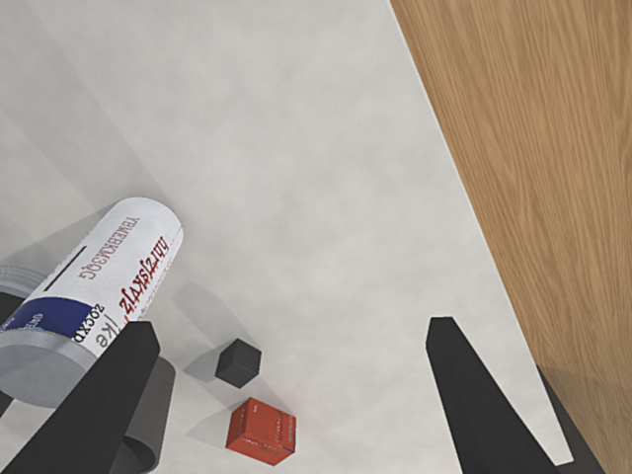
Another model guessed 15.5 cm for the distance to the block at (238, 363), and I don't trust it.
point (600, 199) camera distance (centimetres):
120.3
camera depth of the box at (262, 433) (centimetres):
37.3
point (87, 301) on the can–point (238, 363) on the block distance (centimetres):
17.3
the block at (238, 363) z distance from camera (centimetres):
32.4
